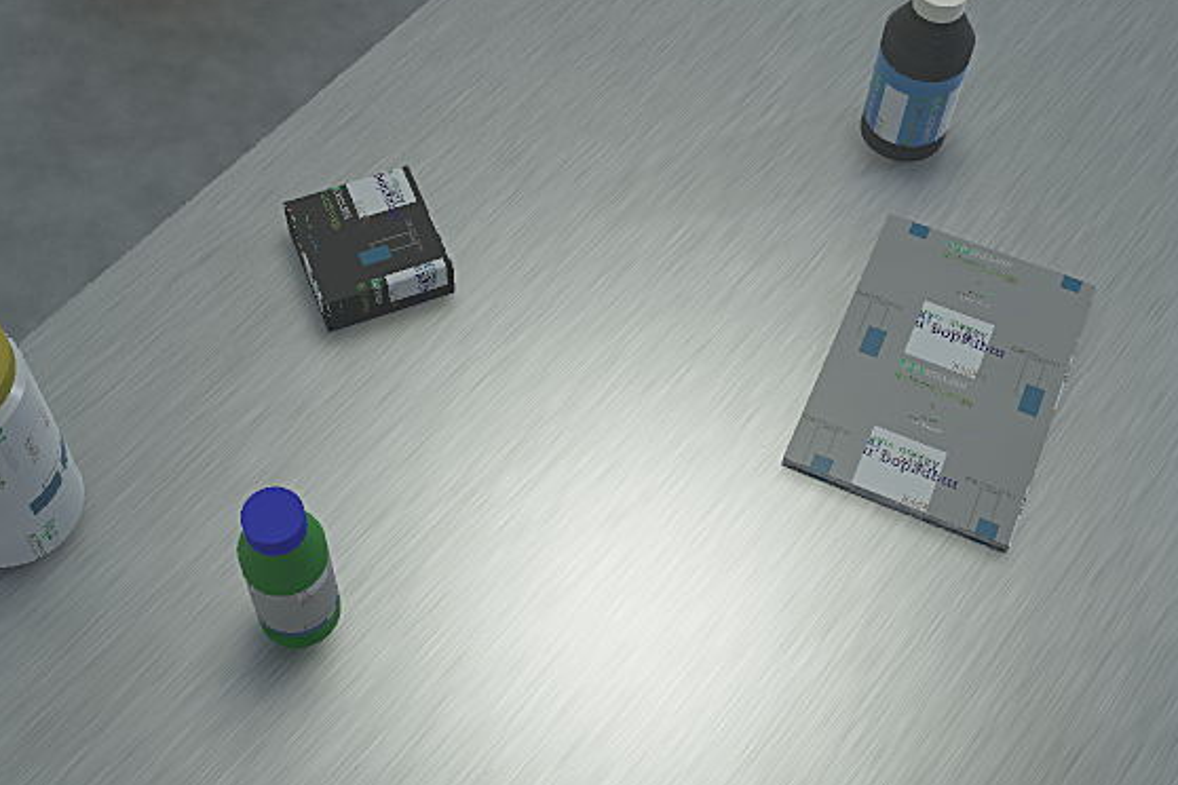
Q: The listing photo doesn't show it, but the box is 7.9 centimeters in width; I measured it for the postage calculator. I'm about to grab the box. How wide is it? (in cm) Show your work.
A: True size = 7.9 cm (from the question)
Answer: 7.9 cm
